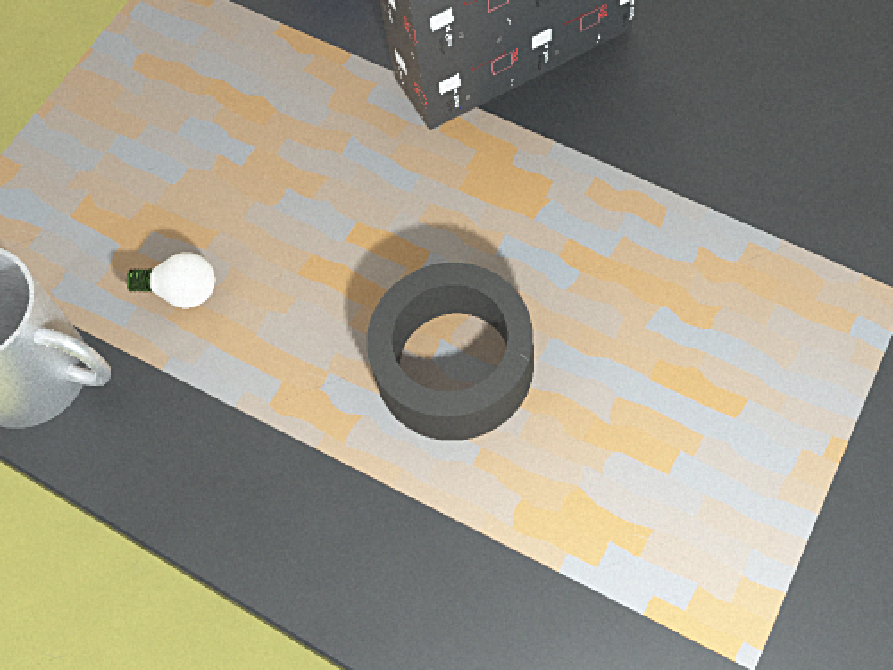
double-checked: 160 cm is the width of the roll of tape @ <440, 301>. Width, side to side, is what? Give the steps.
160 cm can't be right, so I'll go by the picture.
Depth ≈ 86.7 cm
Edge pixels: (368, 351), (533, 351)
Span in pixels = 533 - 368 = 165 px
Focal length ≈ 1330 px
Real span = depth · span in pixels / focal length = 86.7 · 165 / 1330 = 10.8 cm
